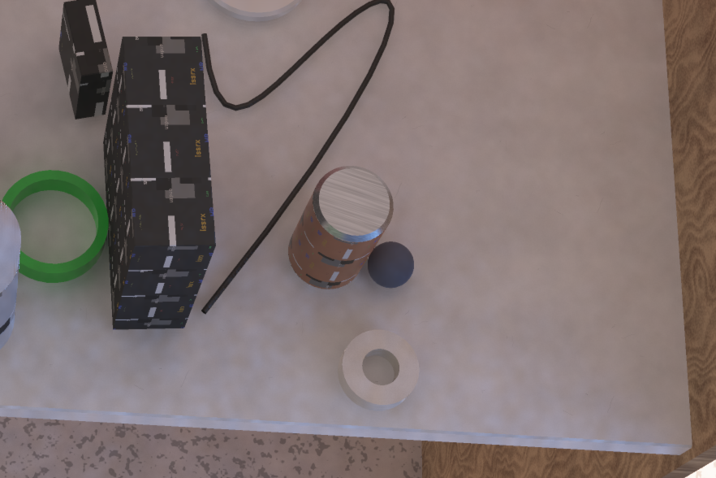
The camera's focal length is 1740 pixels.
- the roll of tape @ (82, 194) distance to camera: 1.48 metres
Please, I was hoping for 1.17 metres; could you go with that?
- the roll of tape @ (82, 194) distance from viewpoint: 1.48 metres
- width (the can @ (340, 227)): 0.06 metres
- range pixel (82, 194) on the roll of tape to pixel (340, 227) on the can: 0.23 metres
